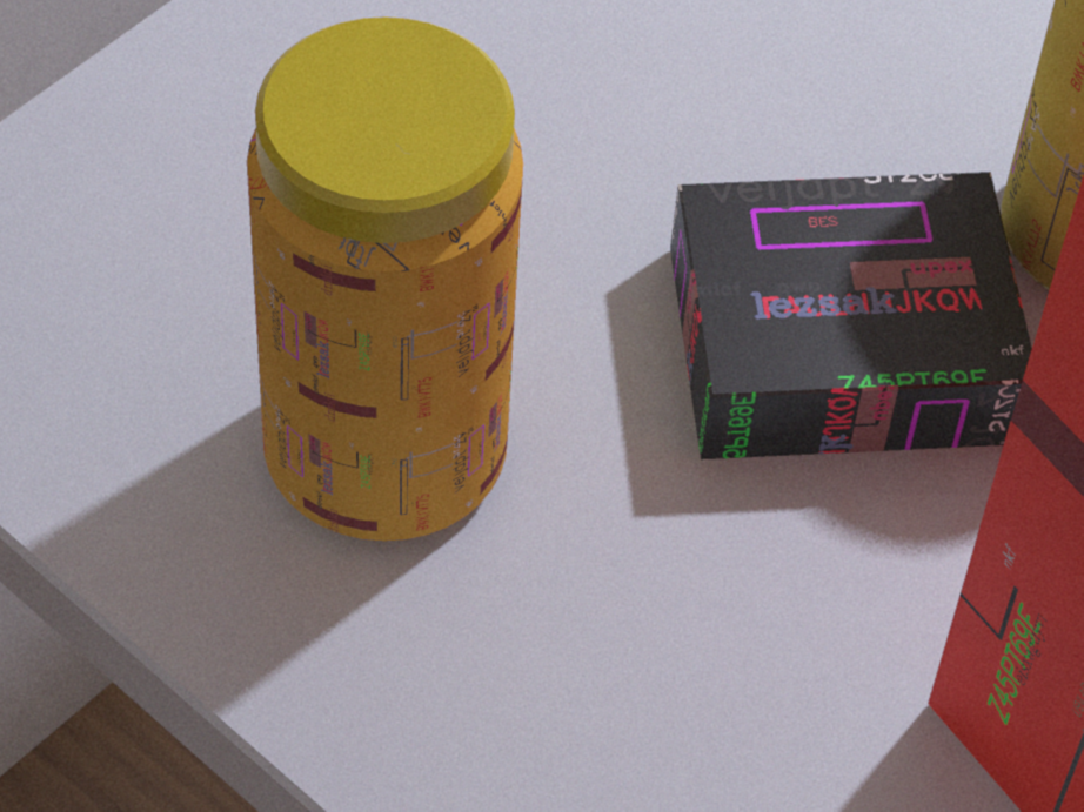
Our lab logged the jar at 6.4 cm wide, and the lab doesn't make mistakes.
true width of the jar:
6.4 cm
